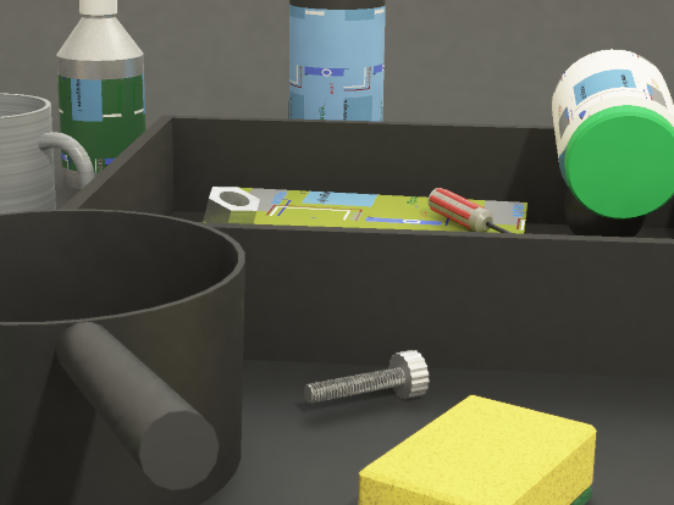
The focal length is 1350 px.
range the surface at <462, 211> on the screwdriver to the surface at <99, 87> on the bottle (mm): 342
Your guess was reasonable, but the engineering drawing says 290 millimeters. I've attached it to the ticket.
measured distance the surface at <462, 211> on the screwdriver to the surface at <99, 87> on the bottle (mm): 290
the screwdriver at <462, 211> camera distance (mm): 753
